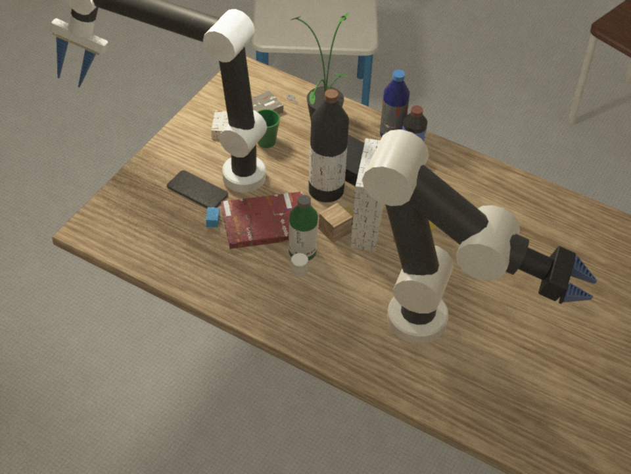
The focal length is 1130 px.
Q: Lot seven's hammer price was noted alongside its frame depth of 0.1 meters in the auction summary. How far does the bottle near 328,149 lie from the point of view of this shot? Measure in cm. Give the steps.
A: Actual span ≈ 8.4 cm
Edges: (310, 145), (346, 146)
Span in pixels = √((346 − 310)² + (146 − 145)²) = 36 px
Distance = focal length × actual span ÷ span in pixels = 1130 × 8.4 ÷ 36 = 263.7 cm
